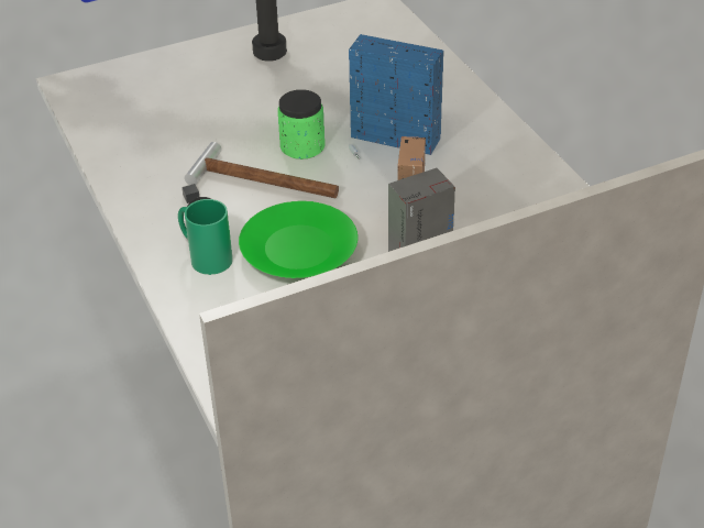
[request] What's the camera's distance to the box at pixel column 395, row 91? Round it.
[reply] 229 cm
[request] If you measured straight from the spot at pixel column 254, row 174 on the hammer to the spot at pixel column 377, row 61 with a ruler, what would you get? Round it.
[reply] 31 cm
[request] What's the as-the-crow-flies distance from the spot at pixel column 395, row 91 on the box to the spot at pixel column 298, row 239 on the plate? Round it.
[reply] 35 cm
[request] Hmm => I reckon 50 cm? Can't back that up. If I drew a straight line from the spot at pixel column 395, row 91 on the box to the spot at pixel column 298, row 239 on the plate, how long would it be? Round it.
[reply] 35 cm
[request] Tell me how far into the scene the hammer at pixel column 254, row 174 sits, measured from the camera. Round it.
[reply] 228 cm
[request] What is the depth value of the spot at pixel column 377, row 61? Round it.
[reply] 226 cm
